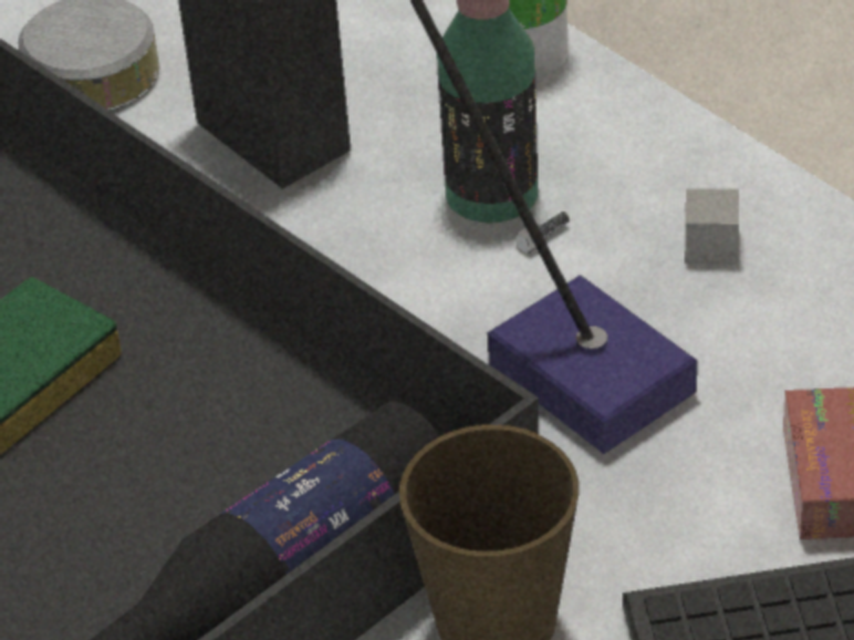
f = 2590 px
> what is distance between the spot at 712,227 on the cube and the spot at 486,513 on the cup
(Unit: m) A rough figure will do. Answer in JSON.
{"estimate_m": 0.3}
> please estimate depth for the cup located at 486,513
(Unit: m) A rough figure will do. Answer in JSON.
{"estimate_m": 1.3}
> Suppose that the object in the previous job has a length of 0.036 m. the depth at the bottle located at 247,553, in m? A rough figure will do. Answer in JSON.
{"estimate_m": 1.3}
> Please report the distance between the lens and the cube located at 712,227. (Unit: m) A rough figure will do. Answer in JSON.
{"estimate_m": 1.5}
